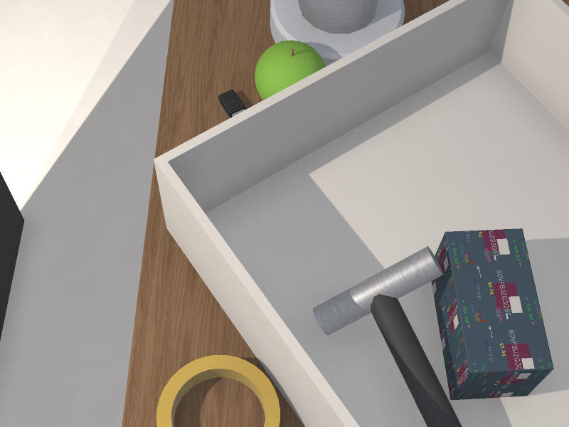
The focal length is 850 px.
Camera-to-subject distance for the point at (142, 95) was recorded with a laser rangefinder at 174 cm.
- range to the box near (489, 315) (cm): 67.6
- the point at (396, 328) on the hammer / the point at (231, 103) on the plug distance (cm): 29.6
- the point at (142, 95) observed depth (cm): 174
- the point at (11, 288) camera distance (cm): 152.7
